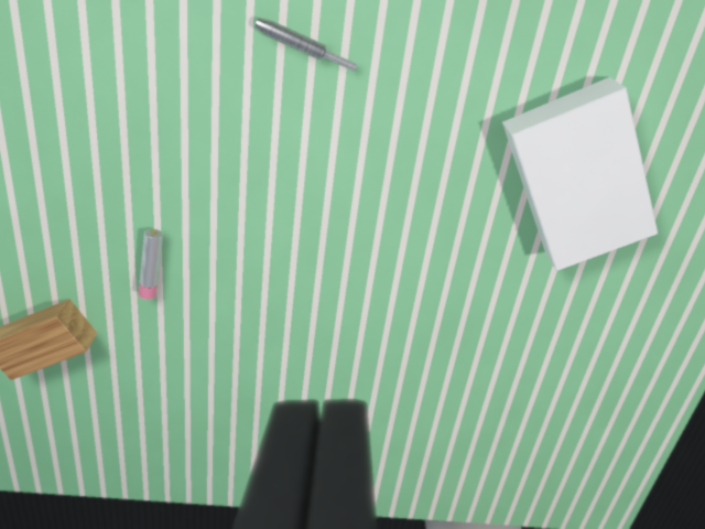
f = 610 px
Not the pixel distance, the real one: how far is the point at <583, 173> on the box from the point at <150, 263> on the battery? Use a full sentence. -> The distance from the point at <583, 173> on the box to the point at <150, 263> on the battery is 248 millimeters.
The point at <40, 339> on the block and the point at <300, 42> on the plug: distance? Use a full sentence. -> From the point at <40, 339> on the block to the point at <300, 42> on the plug it is 238 millimeters.
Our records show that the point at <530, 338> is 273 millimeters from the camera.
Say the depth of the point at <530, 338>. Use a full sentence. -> The camera depth at the point at <530, 338> is 273 millimeters.
